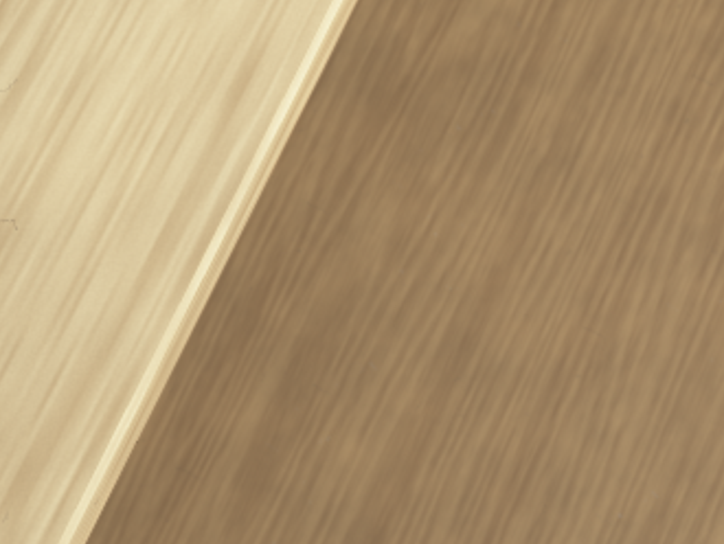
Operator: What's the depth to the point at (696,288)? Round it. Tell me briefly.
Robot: About 57 inches.
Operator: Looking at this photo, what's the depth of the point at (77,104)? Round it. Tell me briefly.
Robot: Maybe 22 inches.
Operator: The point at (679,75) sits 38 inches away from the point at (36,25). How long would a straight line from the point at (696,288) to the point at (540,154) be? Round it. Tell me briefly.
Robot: Straight line: 5 inches.
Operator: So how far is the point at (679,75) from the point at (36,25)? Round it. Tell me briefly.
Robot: It comes to 38 inches.
